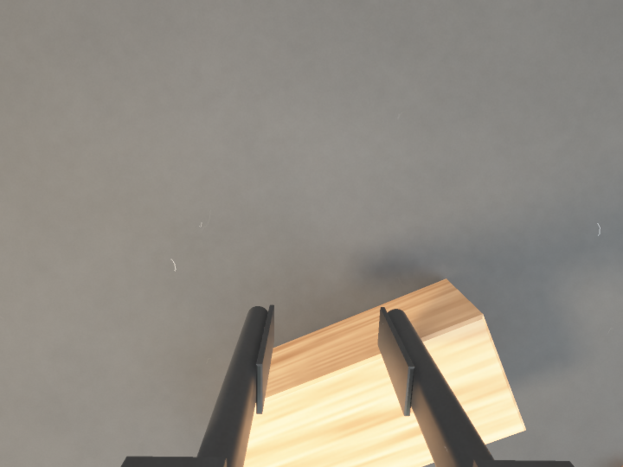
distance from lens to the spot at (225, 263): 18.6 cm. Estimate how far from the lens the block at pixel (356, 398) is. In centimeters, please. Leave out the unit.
15.1
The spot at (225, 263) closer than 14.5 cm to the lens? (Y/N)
N.
